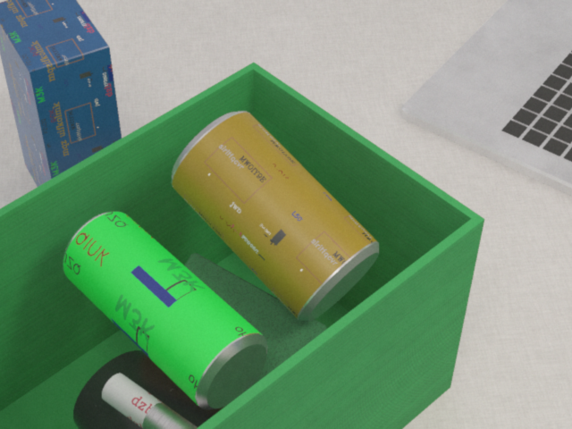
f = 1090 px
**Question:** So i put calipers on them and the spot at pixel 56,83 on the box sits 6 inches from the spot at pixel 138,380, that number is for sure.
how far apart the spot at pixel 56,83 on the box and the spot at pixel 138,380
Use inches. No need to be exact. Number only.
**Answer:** 6

